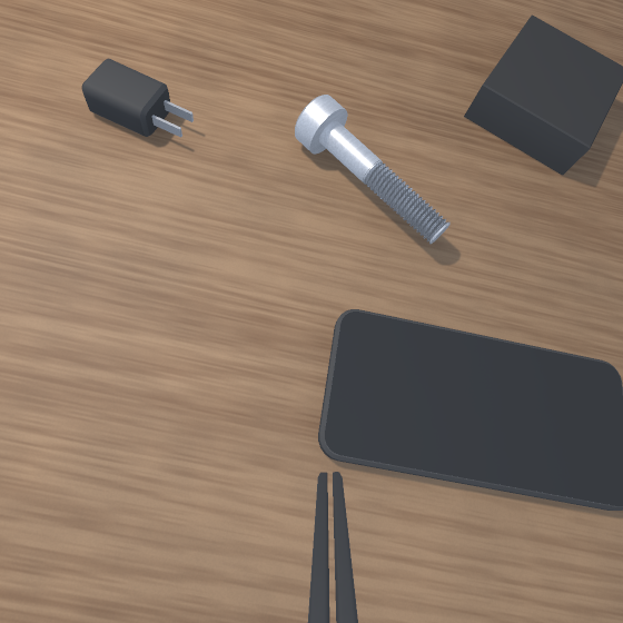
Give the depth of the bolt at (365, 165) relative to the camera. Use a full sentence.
The distance from the camera to the bolt at (365, 165) is 25.6cm.

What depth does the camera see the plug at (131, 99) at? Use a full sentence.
The camera sees the plug at (131, 99) at a depth of 25cm.

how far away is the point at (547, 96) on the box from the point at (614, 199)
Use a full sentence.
A straight line from the point at (547, 96) on the box to the point at (614, 199) would be 8cm long.

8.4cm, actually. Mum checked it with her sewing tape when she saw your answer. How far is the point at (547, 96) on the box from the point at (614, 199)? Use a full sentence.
The segment joining the point at (547, 96) on the box and the point at (614, 199) has a length of 8.4cm.

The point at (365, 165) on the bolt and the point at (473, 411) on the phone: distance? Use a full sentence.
A string stretched from the point at (365, 165) on the bolt to the point at (473, 411) on the phone would measure 14.8cm.

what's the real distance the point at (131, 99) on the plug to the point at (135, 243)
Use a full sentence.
The straight-line distance between the point at (131, 99) on the plug and the point at (135, 243) is 8.3cm.

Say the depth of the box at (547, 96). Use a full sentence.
The depth of the box at (547, 96) is 30.3cm.

